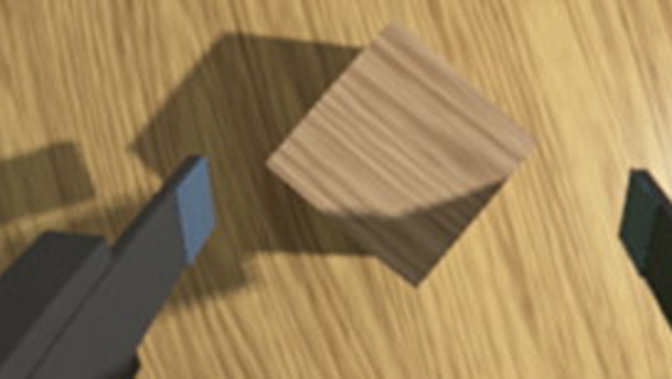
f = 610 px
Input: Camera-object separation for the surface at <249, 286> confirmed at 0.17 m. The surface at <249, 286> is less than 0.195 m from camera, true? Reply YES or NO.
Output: YES.
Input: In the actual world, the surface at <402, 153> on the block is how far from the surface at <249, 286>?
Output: I get 0.069 m.
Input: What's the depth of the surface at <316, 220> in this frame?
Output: The camera is 0.168 m from the surface at <316, 220>.
